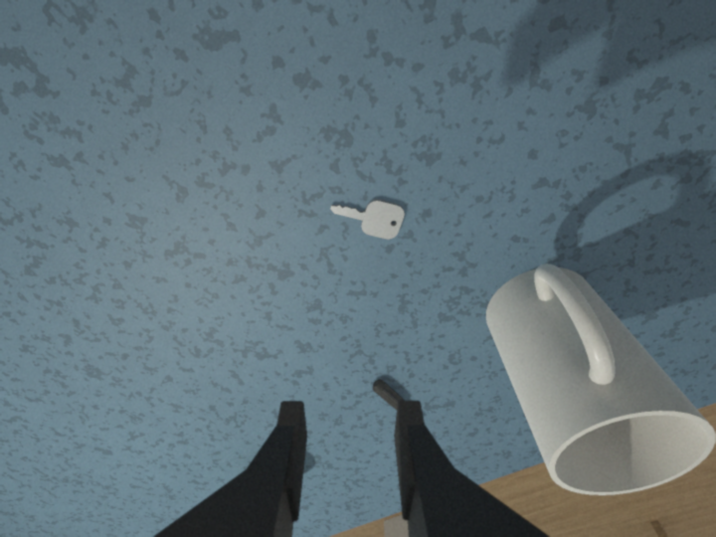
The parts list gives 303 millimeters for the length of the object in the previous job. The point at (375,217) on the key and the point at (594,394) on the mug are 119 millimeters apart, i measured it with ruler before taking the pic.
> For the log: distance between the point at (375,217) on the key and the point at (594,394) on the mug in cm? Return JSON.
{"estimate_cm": 11.9}
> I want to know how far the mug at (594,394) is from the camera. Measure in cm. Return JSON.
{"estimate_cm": 14.2}
